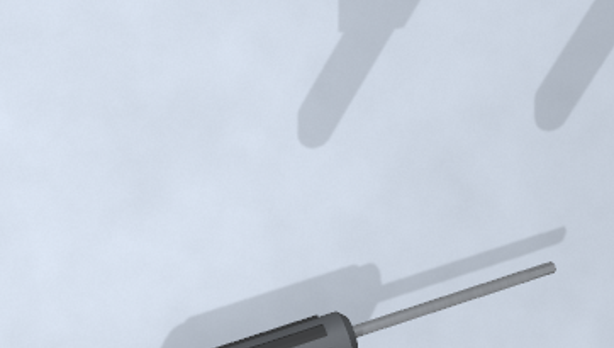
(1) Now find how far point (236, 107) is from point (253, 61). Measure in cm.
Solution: They're about 1.8 centimetres apart.
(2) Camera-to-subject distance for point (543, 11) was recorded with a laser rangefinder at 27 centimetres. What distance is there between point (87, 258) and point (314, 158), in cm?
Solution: 9.2 centimetres
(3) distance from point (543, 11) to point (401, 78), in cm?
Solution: Straight line: 6.1 centimetres.
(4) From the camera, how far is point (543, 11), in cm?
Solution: 27 centimetres from the camera.
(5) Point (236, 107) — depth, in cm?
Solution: The depth is 24.8 centimetres.
